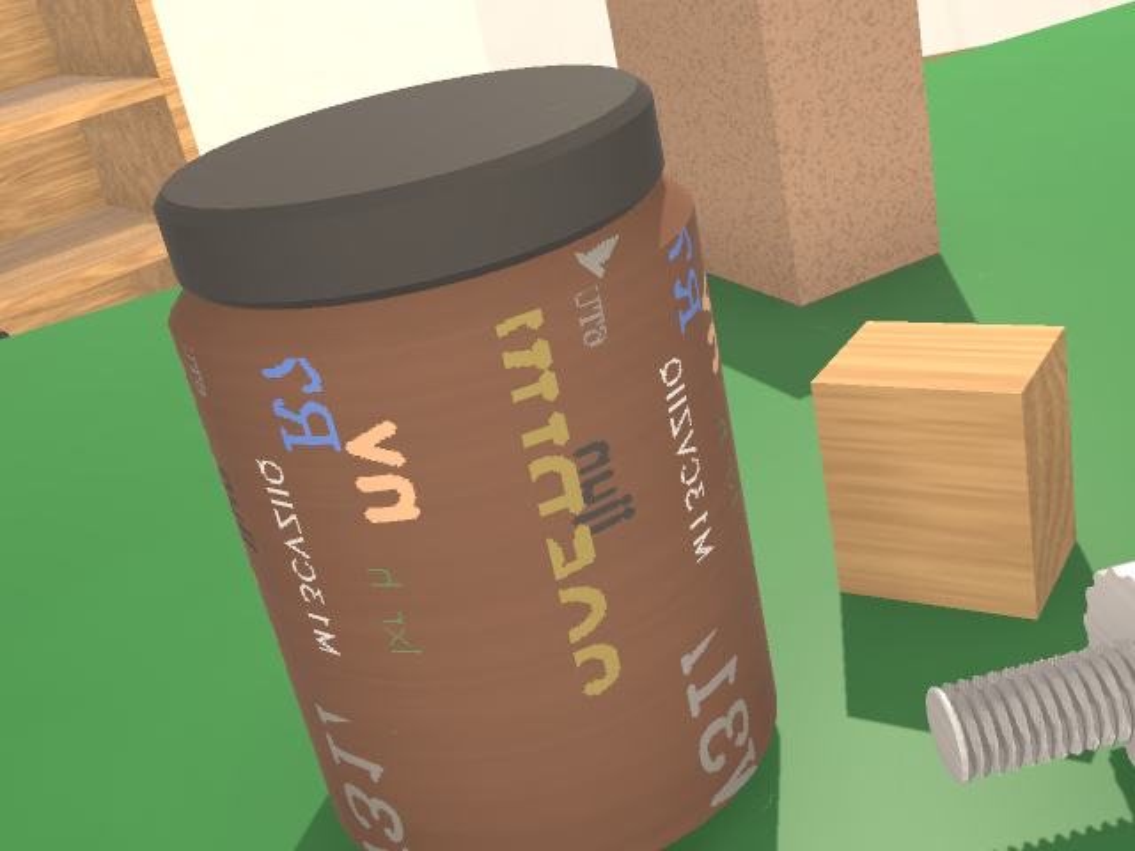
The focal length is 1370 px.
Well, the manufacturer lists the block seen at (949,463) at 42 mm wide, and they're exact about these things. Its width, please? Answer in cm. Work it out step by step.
True span = 4.2 cm, as given
There's nothing to calculate: the width is 4.2 cm.
